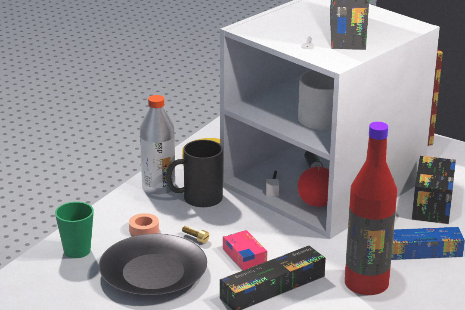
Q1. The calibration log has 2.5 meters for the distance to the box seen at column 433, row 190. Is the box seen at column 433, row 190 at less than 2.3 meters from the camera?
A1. no

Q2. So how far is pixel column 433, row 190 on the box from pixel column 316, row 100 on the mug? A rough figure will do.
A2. approximately 0.3 meters

